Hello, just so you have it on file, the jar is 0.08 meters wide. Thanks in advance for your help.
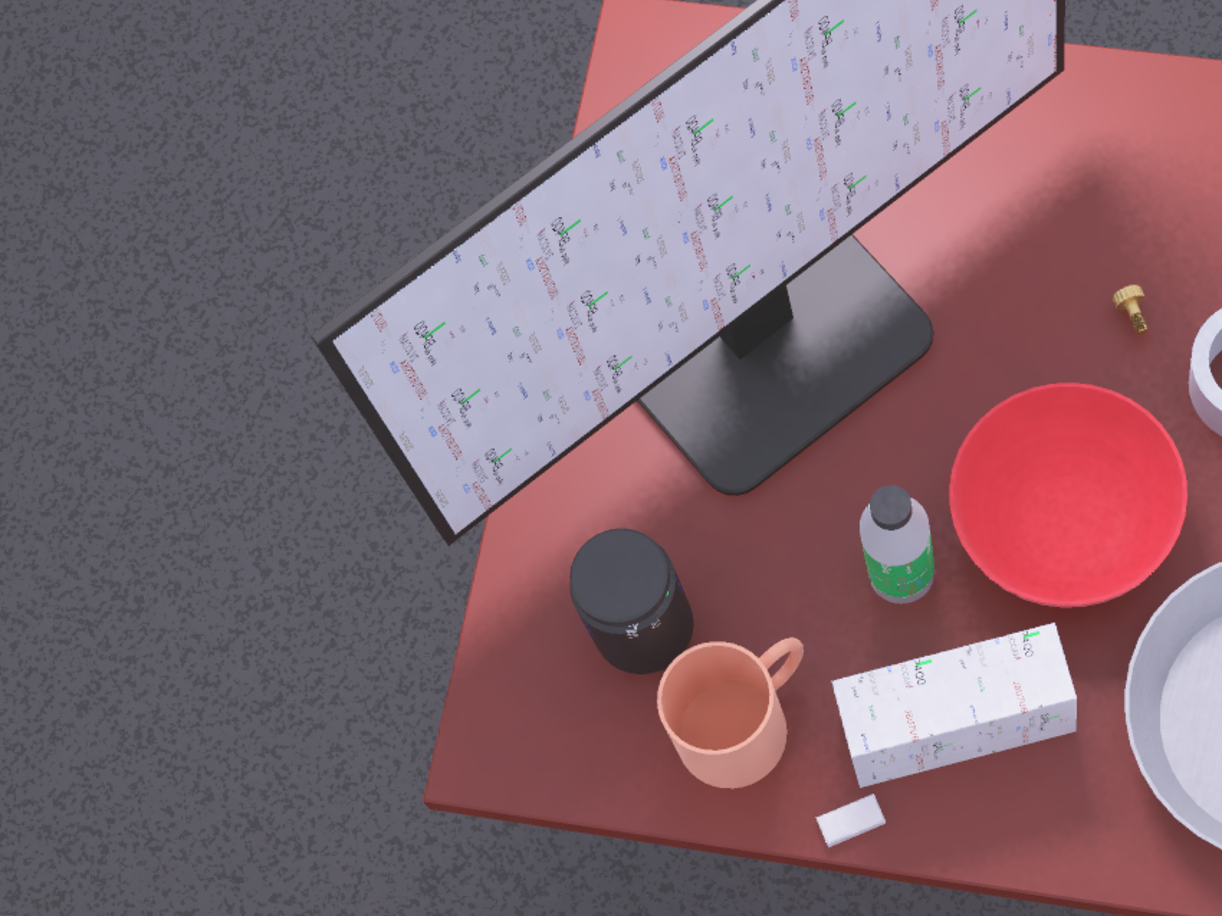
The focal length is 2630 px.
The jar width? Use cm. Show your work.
True size = 8.0 cm (from the question)
So the width is 8.0 cm.
